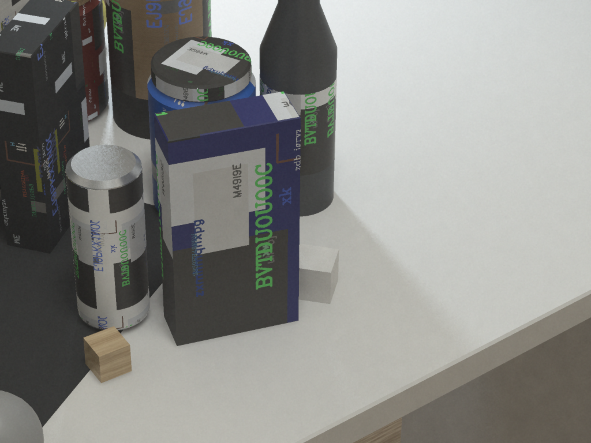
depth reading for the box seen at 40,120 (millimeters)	1237
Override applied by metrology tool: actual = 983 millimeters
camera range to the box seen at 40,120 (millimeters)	983
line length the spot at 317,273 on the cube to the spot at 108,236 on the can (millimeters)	131
